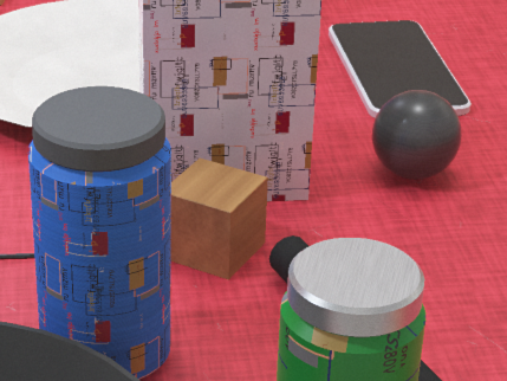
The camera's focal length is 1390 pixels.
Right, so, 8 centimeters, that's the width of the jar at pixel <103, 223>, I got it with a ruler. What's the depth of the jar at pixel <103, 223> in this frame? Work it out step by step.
True size ~ 8.0 cm (given)
Edges: (33, 233), (170, 233)
Size in pixels = 170 - 33 = 137 px
Distance from the camera = focal length * true size / size in pixels = 1390 * 8.0 / 137 = 81.2 cm
